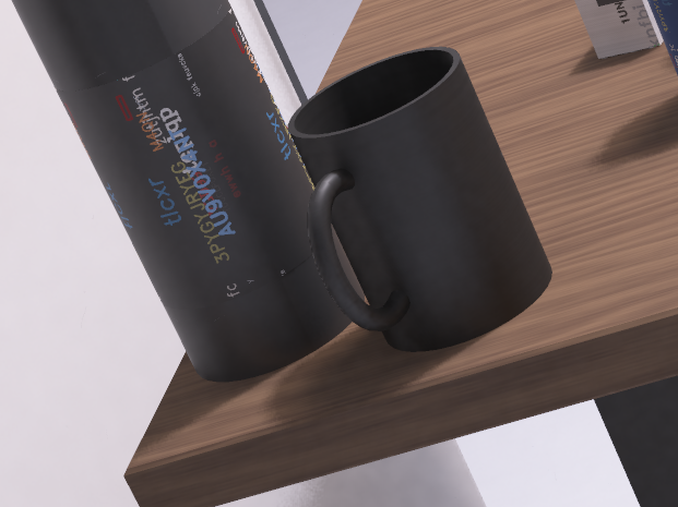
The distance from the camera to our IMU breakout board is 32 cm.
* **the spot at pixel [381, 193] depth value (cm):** 105.5
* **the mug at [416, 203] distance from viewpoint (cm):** 105.6
